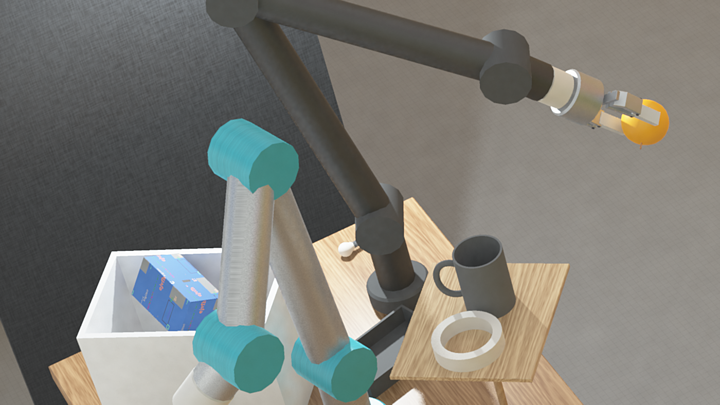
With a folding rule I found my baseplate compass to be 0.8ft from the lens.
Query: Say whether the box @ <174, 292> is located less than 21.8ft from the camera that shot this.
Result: yes
